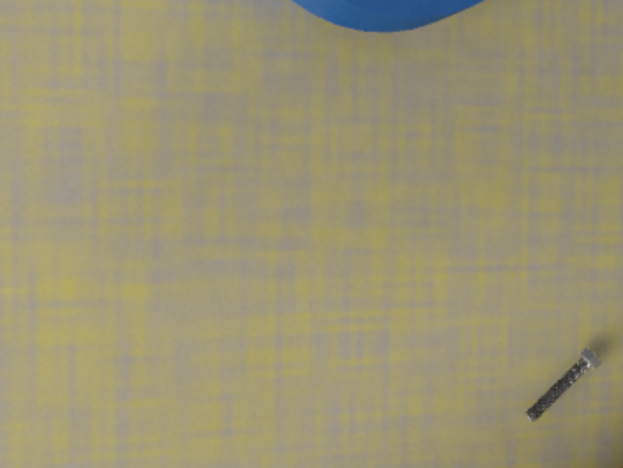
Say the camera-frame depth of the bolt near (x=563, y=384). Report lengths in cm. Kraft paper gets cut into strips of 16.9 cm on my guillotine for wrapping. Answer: 17.5
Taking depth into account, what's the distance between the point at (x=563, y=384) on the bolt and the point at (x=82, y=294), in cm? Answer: 10.5
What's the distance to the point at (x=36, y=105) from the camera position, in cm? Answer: 14.7
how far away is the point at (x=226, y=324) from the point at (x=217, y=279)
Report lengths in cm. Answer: 0.9
